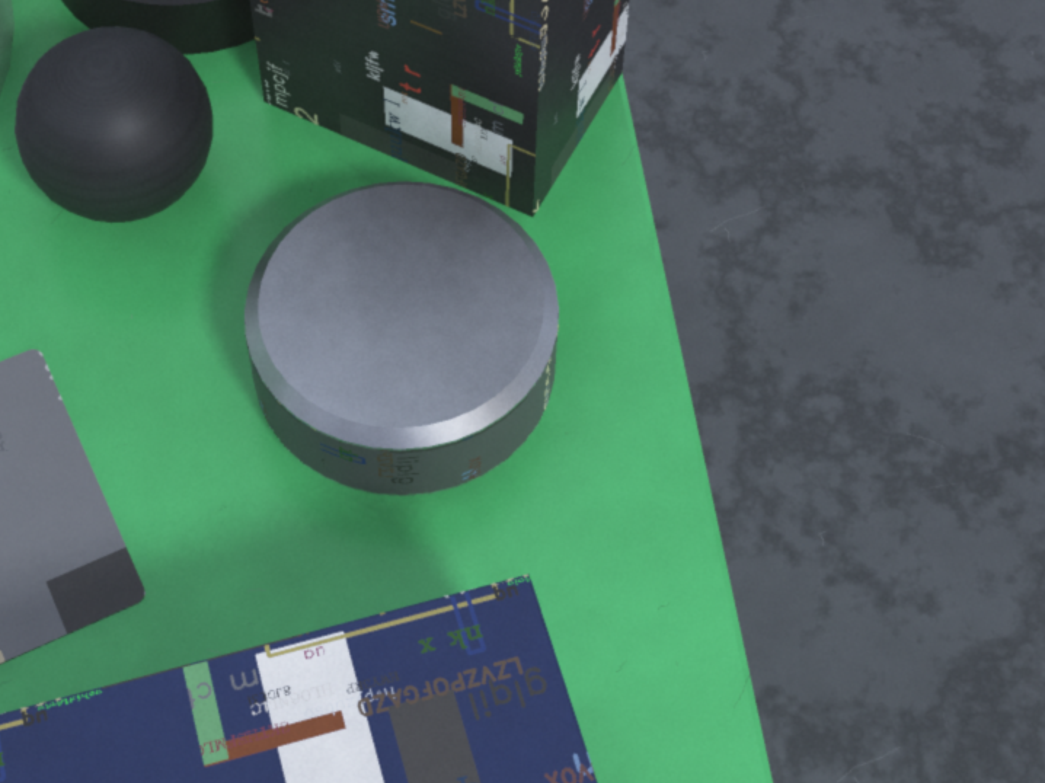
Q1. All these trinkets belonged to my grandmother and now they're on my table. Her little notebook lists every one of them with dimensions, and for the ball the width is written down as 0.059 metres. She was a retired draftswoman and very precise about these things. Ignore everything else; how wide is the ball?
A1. 0.059 metres

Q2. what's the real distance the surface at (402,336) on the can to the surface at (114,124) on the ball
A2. 0.108 metres

